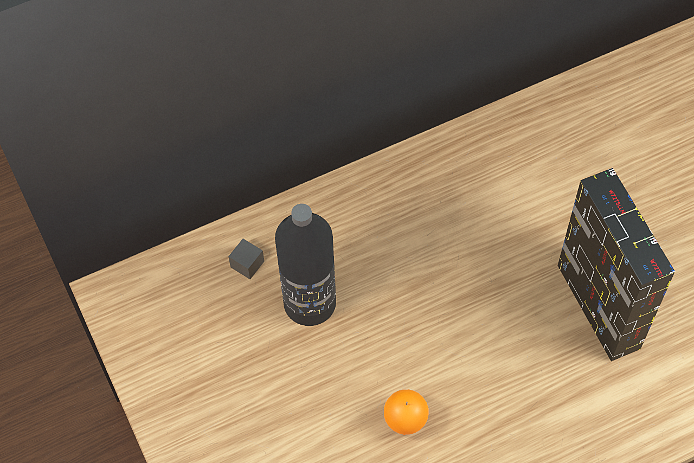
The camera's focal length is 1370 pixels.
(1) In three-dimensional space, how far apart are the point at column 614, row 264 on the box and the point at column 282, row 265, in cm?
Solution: Approximately 50 centimeters
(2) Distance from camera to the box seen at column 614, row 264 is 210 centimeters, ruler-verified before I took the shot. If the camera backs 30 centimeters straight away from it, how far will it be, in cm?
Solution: 240 centimeters
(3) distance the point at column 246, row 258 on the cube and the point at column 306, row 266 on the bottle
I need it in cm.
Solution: Approximately 24 centimeters
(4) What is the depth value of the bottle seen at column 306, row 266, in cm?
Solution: Approximately 212 centimeters
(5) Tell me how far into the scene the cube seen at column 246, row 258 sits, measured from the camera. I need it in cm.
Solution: Approximately 233 centimeters
